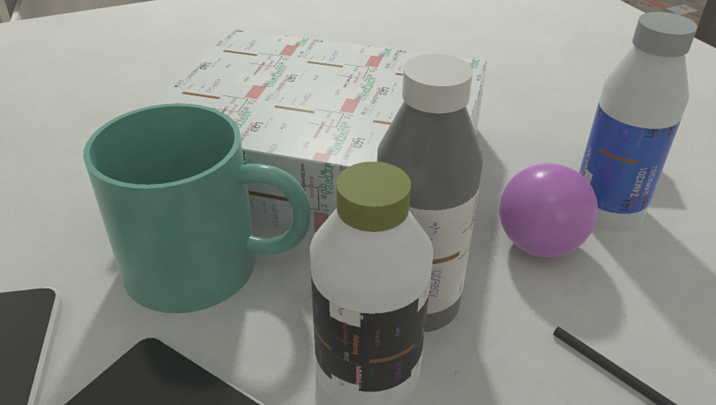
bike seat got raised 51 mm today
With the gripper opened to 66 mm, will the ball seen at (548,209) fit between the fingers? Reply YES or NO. YES
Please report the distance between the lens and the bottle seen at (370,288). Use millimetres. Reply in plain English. Its depth is about 260 mm.
